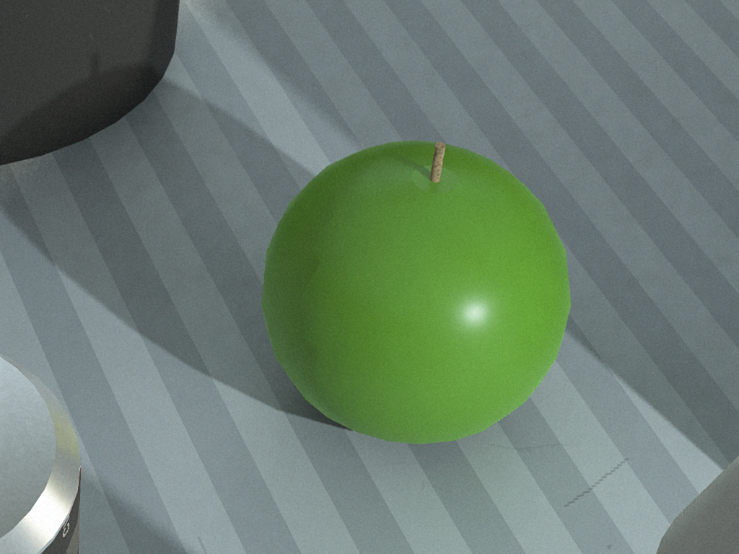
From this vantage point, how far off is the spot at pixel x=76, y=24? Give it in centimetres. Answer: Depth: 56.4 centimetres.
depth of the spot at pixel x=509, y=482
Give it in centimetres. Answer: Its depth is about 50.4 centimetres.
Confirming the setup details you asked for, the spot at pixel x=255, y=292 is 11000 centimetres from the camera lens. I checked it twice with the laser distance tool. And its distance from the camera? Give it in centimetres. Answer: It looks closer to 55 centimetres, so I'd double-check that 11000 centimetres.
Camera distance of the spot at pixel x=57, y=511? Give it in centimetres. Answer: 31.9 centimetres, roughly.
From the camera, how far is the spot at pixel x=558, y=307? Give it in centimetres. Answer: Around 48.4 centimetres.
